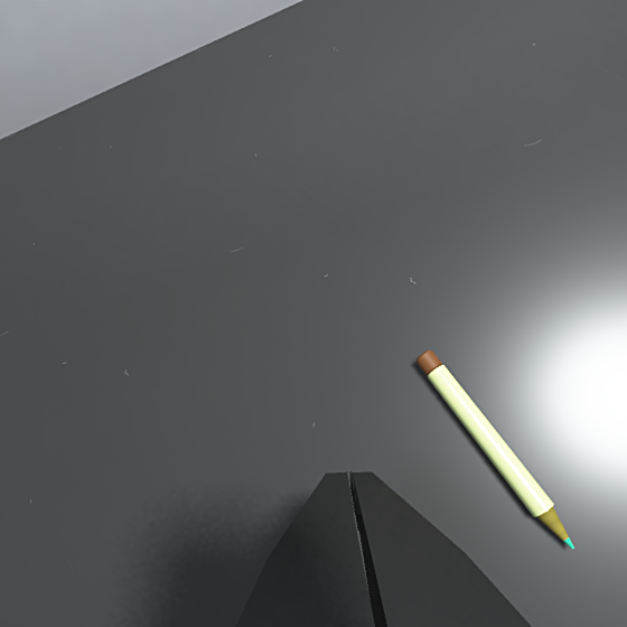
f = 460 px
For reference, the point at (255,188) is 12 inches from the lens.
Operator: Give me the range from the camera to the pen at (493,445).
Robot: 8.2 inches.
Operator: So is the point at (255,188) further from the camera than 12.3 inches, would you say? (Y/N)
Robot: N.
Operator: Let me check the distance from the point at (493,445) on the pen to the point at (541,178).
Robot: 5.8 inches.
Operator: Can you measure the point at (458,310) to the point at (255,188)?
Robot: 6.1 inches.
